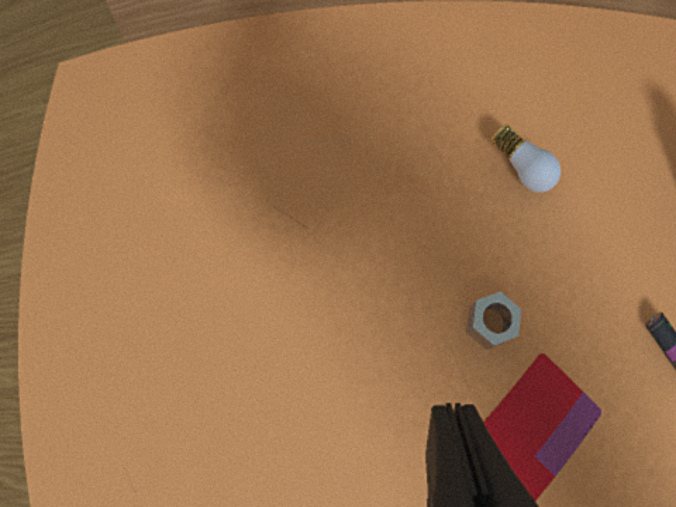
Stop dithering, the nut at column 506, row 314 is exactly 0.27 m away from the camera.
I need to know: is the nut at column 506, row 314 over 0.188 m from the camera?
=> yep
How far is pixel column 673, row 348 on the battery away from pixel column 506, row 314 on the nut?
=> 0.134 m
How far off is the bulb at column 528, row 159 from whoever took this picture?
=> 0.29 m
